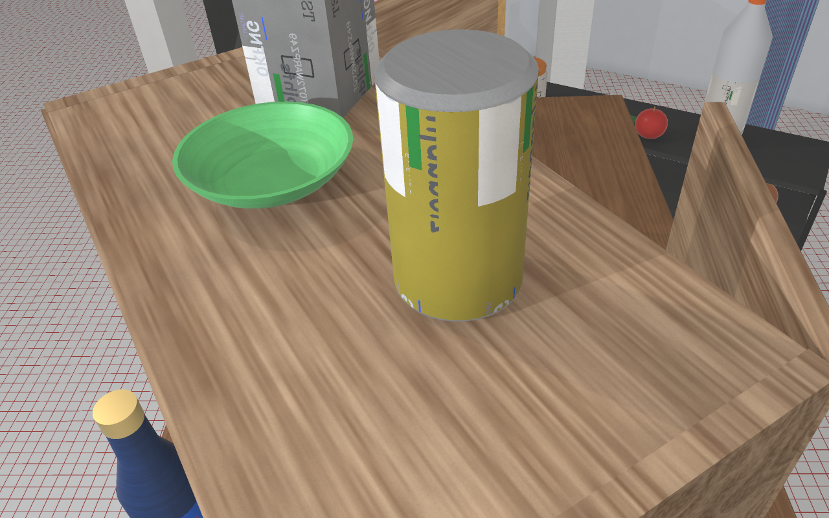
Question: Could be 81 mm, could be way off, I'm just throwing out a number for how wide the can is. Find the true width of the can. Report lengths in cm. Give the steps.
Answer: Distance ≈ 28.9 cm
Opposite edges: (383, 169), (530, 180)
Apparent span = sqrt((530 - 383)^2 + (180 - 169)^2) = 147 px
Focal length ≈ 680 px
Real span = distance * apparent span / focal length = 28.9 * 147 / 680 = 6.2 cm
